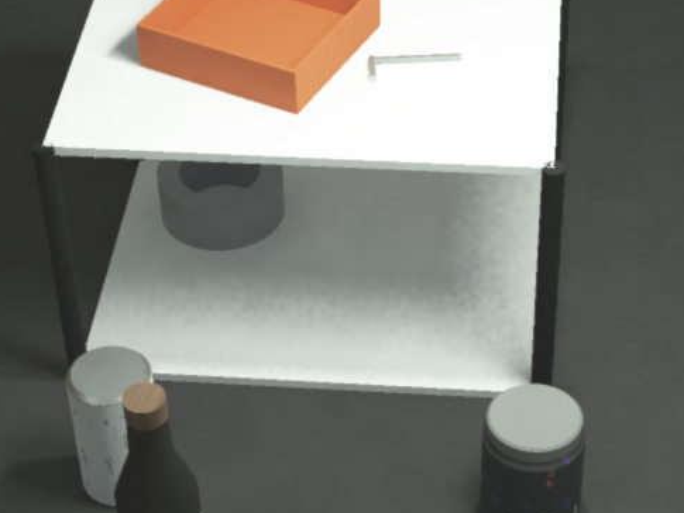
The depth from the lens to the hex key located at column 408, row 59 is 1.58 meters.
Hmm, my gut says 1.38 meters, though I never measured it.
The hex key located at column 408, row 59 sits 1.58 meters from the camera.
